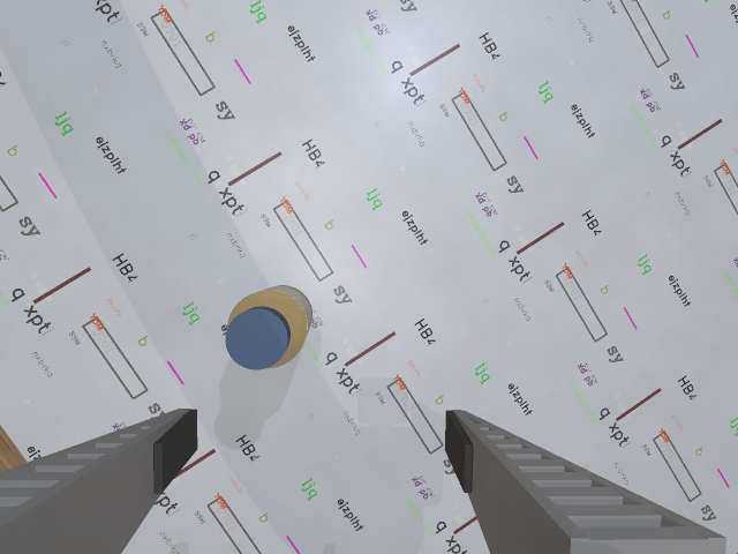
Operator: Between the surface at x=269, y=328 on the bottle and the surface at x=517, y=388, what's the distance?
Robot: Approx. 211 mm
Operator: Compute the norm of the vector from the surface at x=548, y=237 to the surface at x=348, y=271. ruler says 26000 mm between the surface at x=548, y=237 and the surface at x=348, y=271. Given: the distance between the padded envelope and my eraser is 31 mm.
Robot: That 26000 mm doesn't fit this picture. I'd estimate 158 mm.
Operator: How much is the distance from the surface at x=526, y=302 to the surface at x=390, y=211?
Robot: Approx. 128 mm
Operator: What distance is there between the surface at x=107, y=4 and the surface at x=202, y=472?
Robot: Approx. 339 mm
